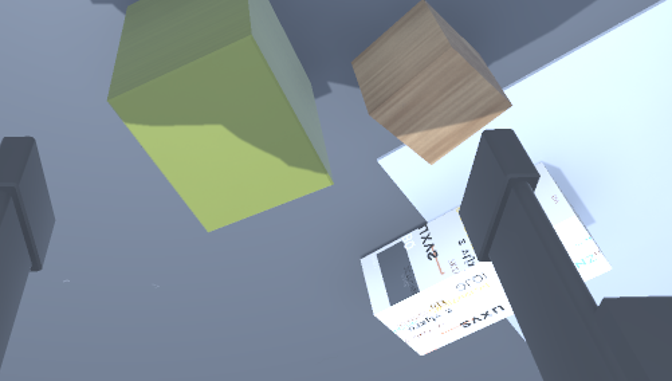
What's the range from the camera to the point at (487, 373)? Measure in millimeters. 455 mm.
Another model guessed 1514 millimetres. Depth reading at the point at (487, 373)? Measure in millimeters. 455 mm.
